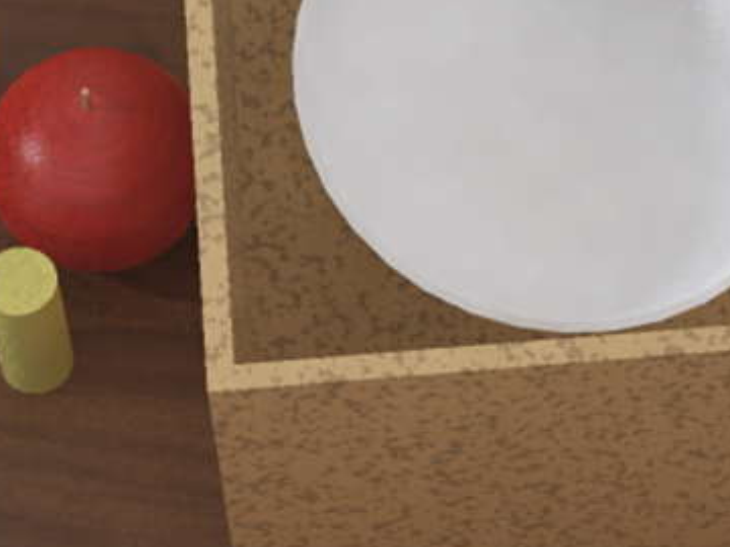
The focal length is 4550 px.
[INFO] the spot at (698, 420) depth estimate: 1.3 metres
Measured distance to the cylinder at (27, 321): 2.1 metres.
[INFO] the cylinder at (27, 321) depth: 2.1 metres
